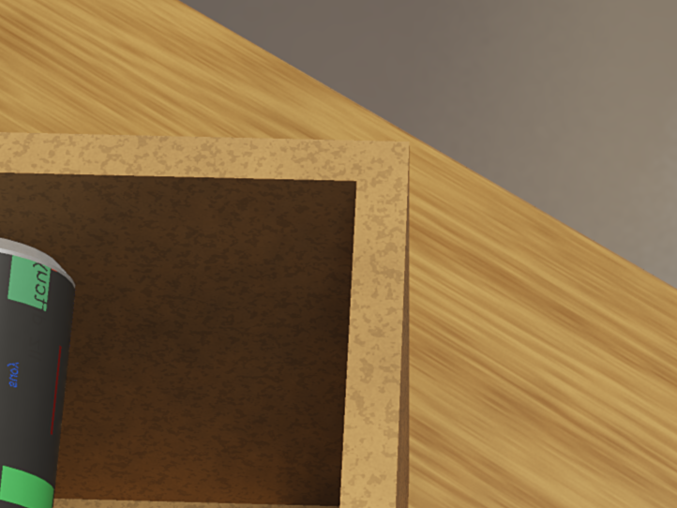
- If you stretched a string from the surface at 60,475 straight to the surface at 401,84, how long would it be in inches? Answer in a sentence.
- Measured in 3D, the distance from the surface at 60,475 to the surface at 401,84 is 37.6 in.
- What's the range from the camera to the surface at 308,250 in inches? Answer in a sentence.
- The surface at 308,250 sits 25.4 in from the camera.
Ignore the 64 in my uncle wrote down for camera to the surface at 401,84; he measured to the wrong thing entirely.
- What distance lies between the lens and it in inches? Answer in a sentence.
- Along the camera's viewing axis, the surface at 401,84 is 66.1 in out.
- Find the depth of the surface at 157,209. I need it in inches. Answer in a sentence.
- The depth at the surface at 157,209 is 24.9 in.
